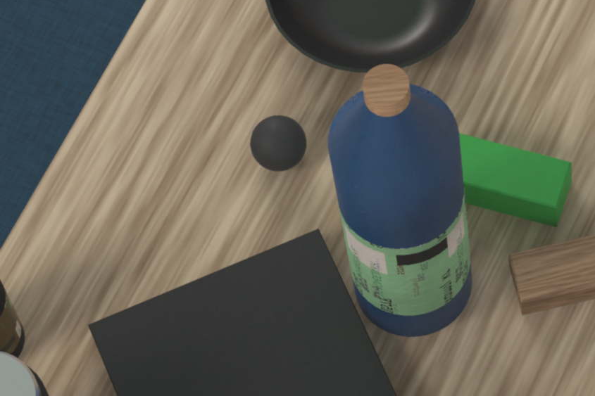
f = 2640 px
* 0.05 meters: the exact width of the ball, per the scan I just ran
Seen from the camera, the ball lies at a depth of 2.33 meters.
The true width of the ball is 0.05 meters.
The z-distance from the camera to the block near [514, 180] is 2.31 meters.
